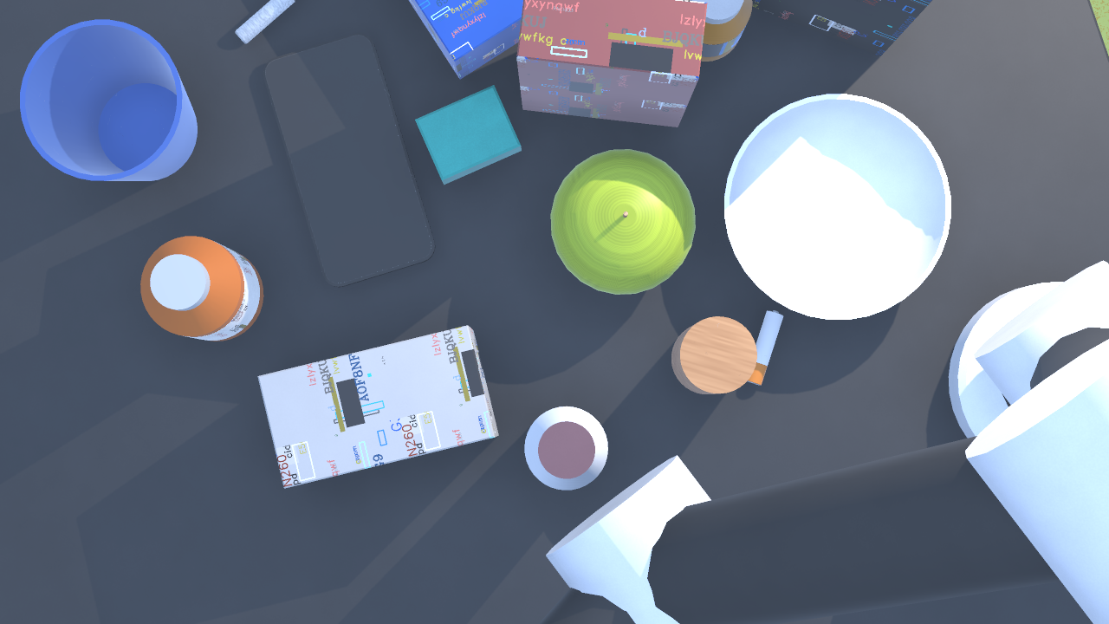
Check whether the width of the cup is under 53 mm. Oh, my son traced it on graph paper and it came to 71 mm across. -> No
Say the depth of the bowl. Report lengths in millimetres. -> 883
